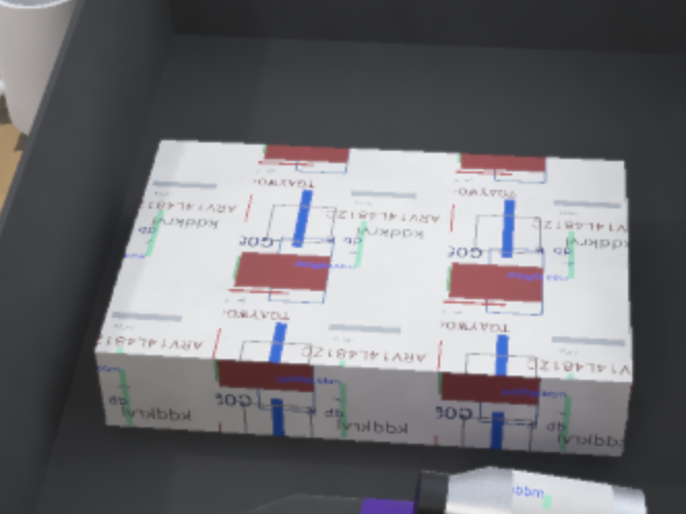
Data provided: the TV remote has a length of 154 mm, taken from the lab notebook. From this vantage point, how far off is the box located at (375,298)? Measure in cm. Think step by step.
Actual span ≈ 29.2 cm
Opposite edges: (118, 278), (628, 309)
Span in pixels = √((628 - 118)² + (309 - 278)²) = 511 px
Focal length ≈ 1640 px
Distance = focal length × actual span / span in pixels = 1640 × 29.2 / 511 = 93.7 cm
